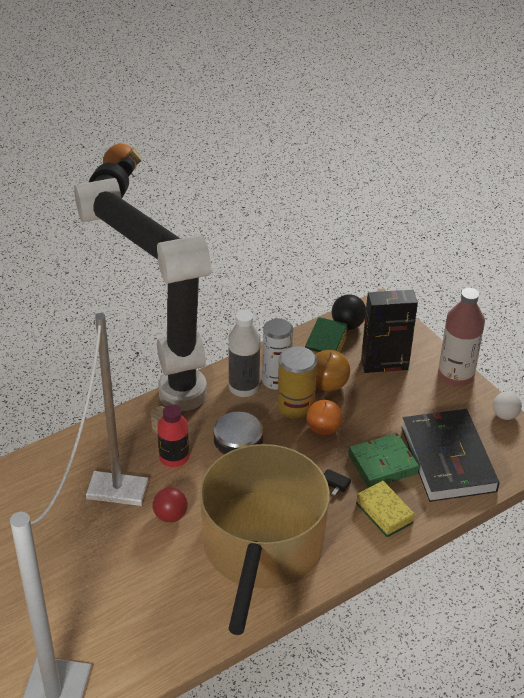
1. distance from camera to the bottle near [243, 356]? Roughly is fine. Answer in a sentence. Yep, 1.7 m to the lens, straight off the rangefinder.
That's given as 1.7 m.
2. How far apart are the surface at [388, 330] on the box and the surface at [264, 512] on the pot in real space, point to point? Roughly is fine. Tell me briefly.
Straight line: 0.3 m.
